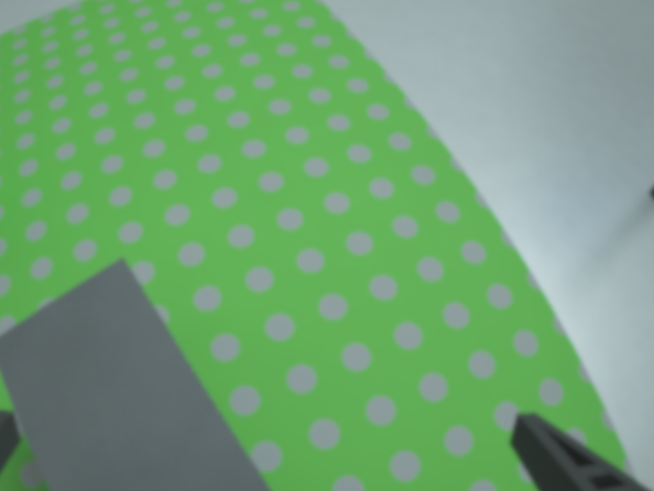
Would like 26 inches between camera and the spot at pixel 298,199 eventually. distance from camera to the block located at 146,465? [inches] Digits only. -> 4.4
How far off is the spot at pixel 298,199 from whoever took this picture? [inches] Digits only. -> 9
